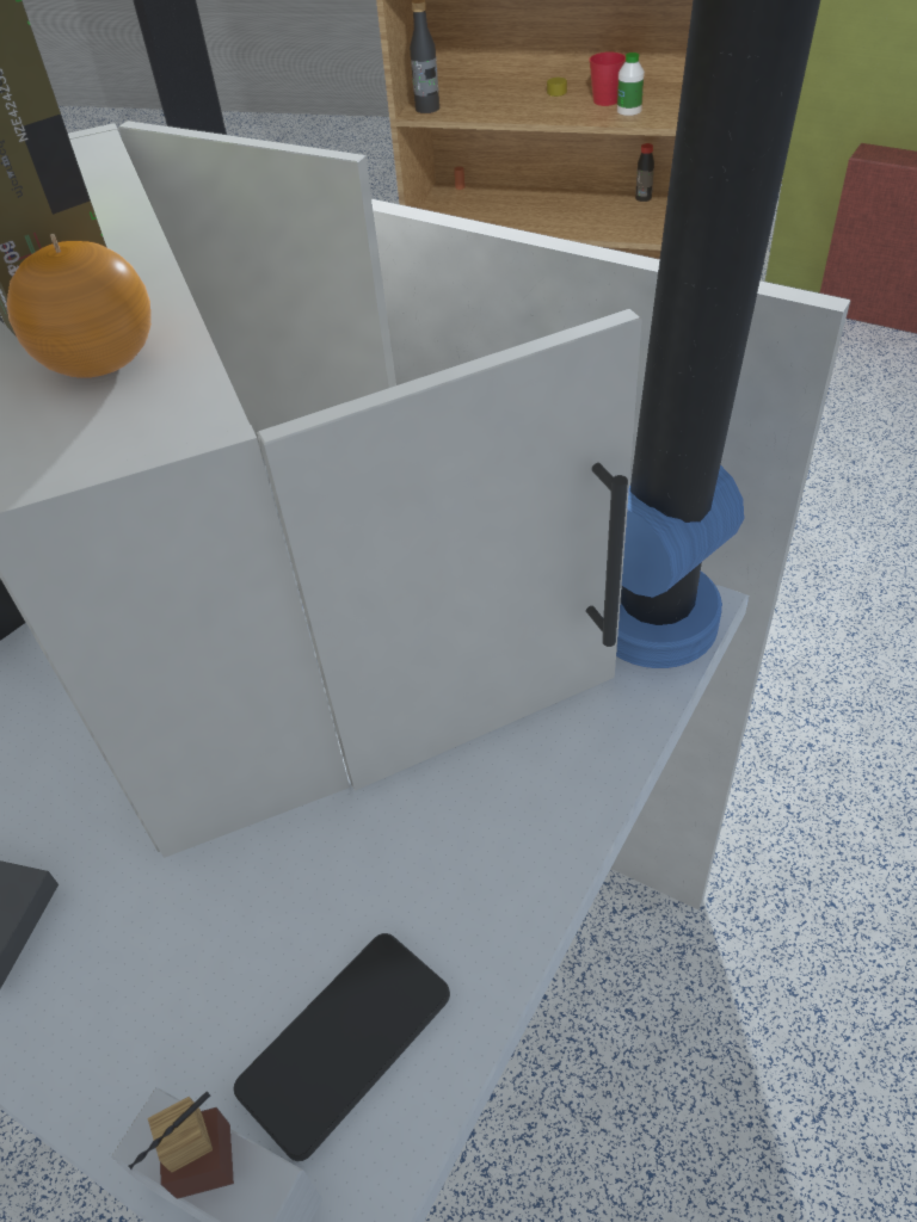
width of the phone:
72 millimetres
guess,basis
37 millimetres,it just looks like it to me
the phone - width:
72 millimetres
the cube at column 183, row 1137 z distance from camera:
540 millimetres
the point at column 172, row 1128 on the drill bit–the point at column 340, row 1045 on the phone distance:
161 millimetres
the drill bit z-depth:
541 millimetres
